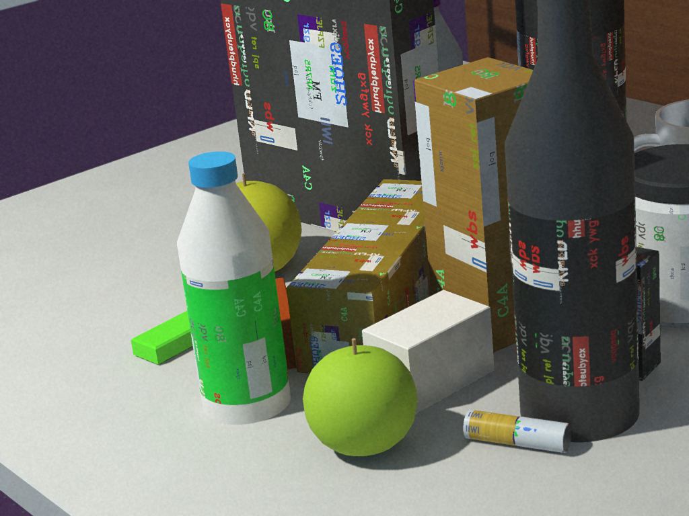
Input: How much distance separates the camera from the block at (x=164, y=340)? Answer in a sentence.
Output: The block at (x=164, y=340) has a depth from the camera of 1.07m.
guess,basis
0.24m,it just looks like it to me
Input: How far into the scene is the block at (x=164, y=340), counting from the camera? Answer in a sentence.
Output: The range from the camera to the block at (x=164, y=340) is 1.07m.
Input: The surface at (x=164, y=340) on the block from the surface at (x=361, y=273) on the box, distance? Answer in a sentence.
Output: As the crow flies, the surface at (x=164, y=340) on the block to the surface at (x=361, y=273) on the box is 0.16m.
